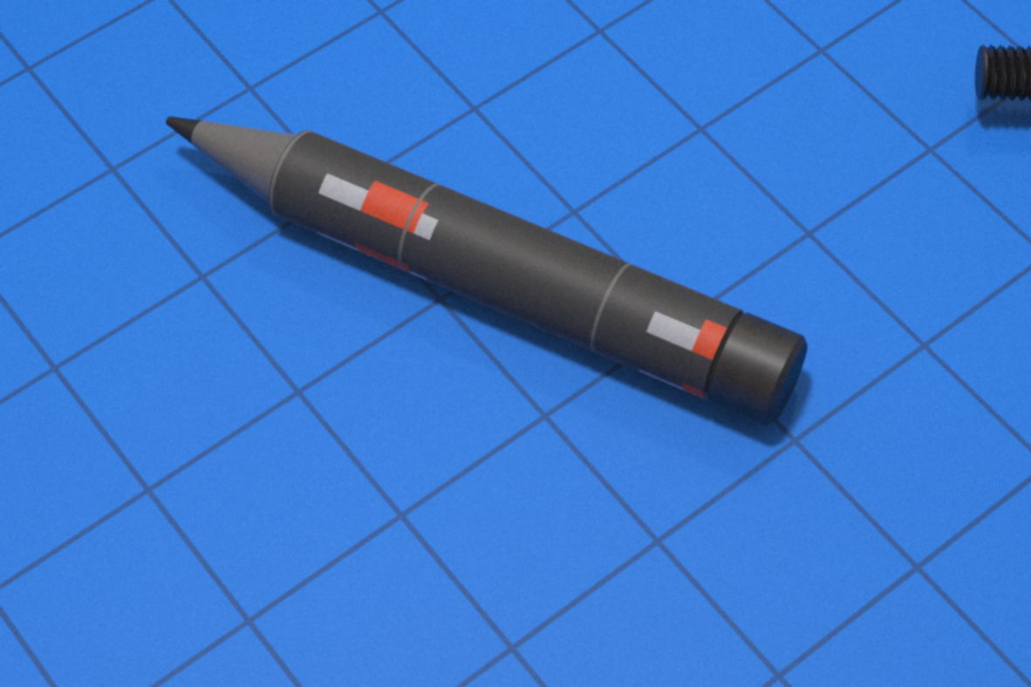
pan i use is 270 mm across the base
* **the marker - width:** 15 mm.
